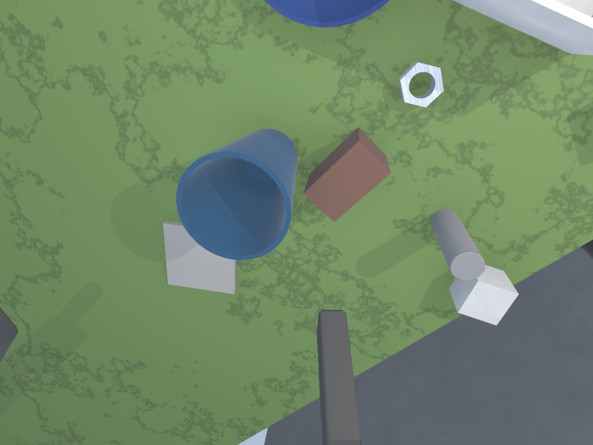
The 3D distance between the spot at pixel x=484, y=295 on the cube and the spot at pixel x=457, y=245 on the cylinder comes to 7.2cm.
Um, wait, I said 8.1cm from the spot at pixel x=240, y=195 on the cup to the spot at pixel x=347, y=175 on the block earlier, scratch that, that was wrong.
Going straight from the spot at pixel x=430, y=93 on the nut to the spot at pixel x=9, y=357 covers 53.1cm.
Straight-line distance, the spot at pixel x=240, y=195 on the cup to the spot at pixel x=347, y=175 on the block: 7.9cm.
